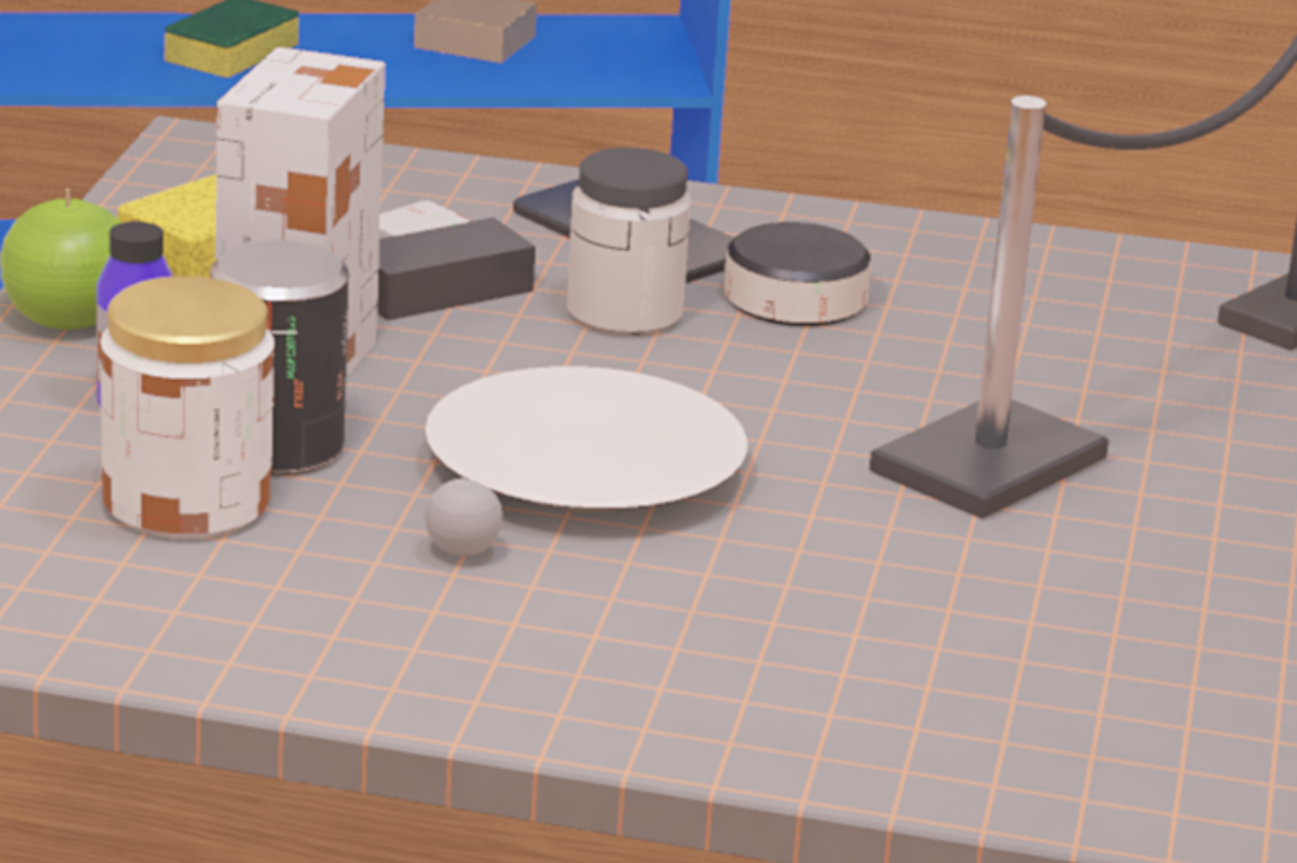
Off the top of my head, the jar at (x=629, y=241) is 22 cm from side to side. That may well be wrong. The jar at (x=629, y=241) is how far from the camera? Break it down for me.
Real size ≈ 6.7 cm
Opposite edges: (570, 237), (686, 244)
Size in pixels = sqrt((686 - 570)^2 + (244 - 237)^2) = 116 px
Focal length ≈ 3740 px
Depth = focal length * real size / size in pixels = 3740 * 6.7 / 116 = 216.0 cm
